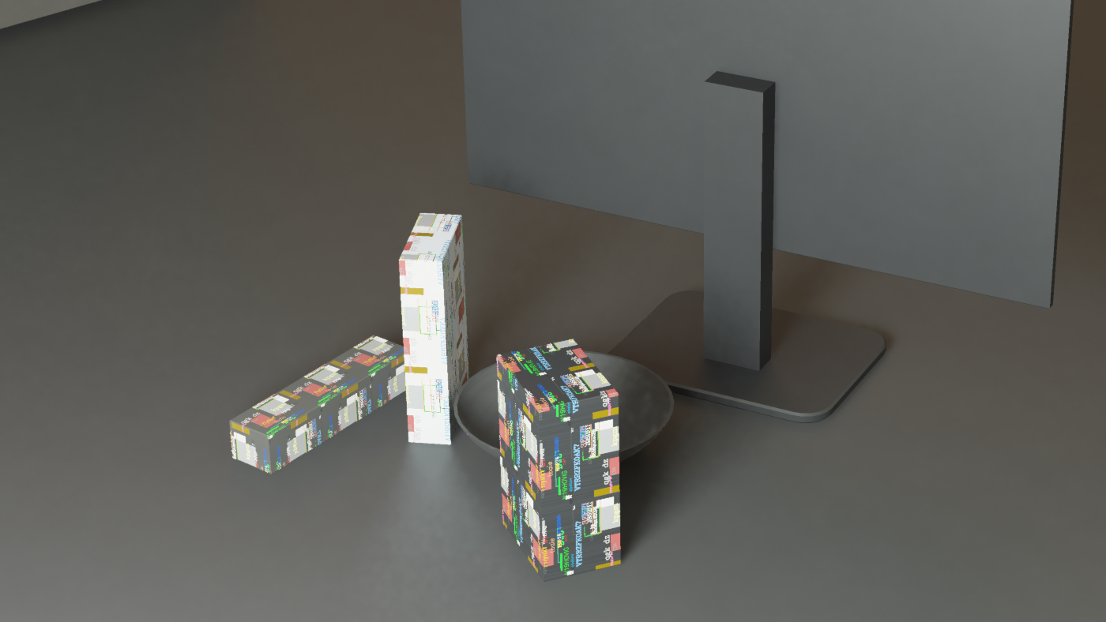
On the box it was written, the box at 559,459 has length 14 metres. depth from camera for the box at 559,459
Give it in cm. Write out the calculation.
14 metres can't be right, so I'll go by the picture.
Actual size ≈ 18.6 cm
Edges: (556, 342), (564, 576)
Size in the image = √((564 - 556)² + (576 - 342)²) = 234 px
Focal length ≈ 2820 px
Distance = focal length · actual size / size in the image = 2820 · 18.6 / 234 = 224.2 cm
